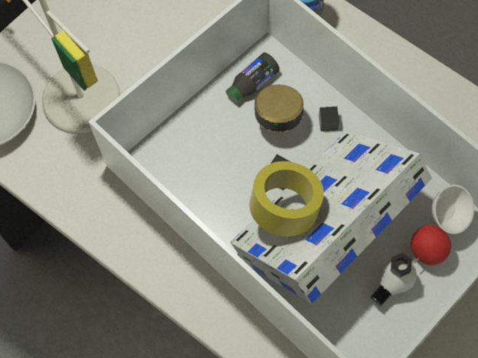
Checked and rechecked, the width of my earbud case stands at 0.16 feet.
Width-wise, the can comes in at 0.3 feet.
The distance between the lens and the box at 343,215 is 4.3 feet.
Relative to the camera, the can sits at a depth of 4.8 feet.
